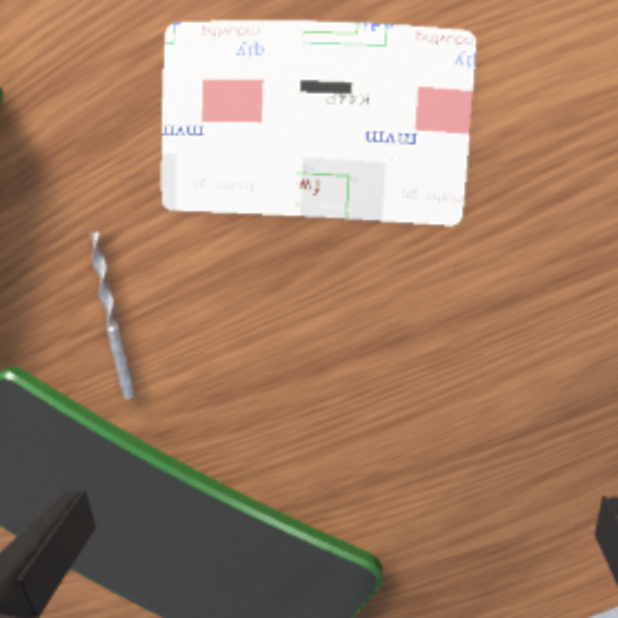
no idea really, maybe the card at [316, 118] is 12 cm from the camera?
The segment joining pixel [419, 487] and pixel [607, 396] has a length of 6.8 cm.
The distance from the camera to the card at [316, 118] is 15.8 cm.
